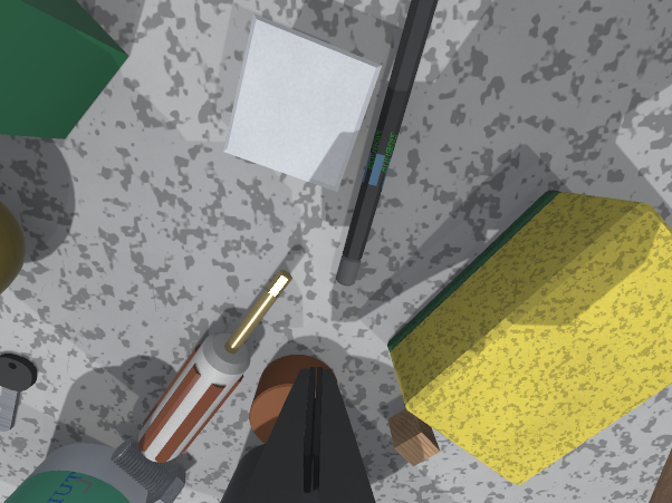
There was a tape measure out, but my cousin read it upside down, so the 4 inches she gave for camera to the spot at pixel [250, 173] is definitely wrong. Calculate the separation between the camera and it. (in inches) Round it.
5 inches.
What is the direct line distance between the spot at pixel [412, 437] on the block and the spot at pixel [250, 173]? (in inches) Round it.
6 inches.
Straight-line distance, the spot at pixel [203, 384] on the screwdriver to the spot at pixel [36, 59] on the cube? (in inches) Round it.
5 inches.
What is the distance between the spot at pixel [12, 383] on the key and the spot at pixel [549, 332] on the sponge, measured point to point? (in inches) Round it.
10 inches.
